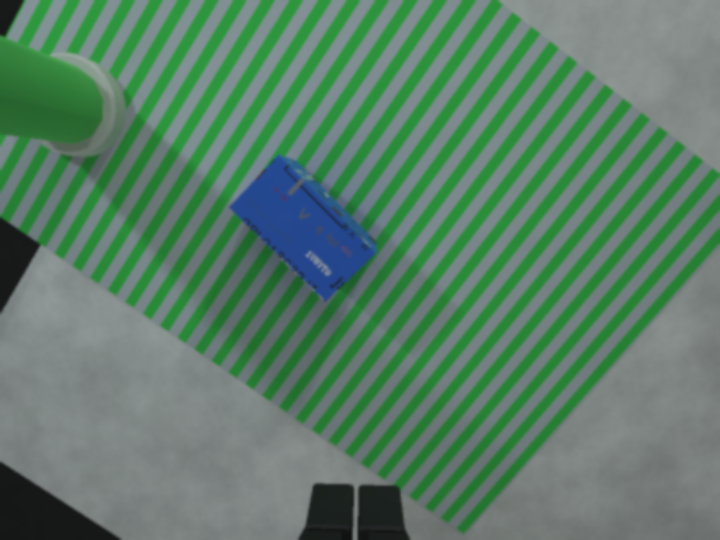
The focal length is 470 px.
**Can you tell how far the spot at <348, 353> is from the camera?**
47.6 cm

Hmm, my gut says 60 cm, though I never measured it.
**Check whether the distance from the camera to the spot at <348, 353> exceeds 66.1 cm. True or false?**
False

